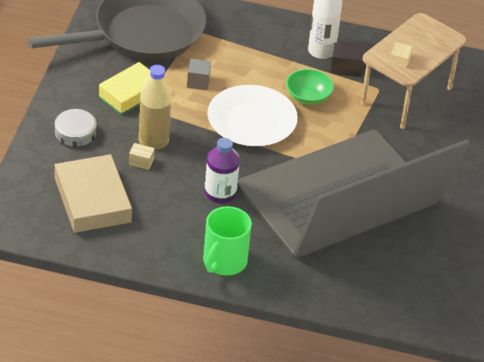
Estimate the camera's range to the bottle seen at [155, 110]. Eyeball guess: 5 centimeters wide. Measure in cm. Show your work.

Physical size ≈ 6.0 cm
Edge pixels: (140, 106), (169, 107)
Size in pixels = √((169 - 140)² + (107 - 106)²) = 29 px
Focal length ≈ 1880 px
Depth = focal length · physical size / size in pixels = 1880 · 6.0 / 29 = 389.0 cm
